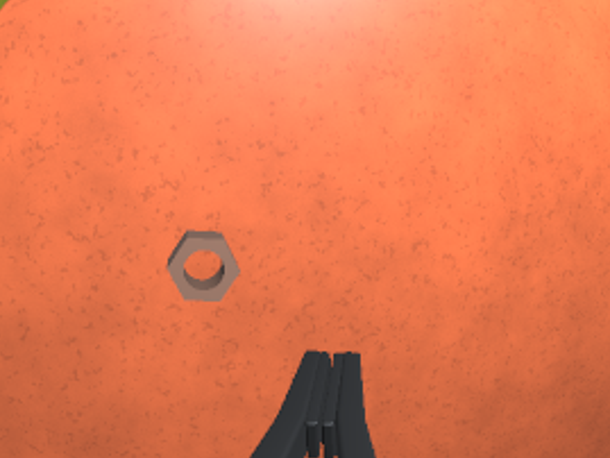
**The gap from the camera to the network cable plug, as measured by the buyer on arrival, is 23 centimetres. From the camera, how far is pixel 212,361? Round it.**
Roughly 33 centimetres.

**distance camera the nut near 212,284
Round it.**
That's 30 centimetres.

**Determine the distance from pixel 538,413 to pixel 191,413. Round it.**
About 33 centimetres apart.

